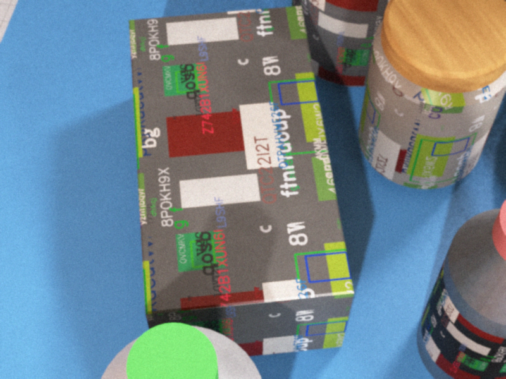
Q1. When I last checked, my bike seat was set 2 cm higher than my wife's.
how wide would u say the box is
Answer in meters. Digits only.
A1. 0.09

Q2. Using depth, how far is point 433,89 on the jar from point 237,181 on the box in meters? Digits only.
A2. 0.1

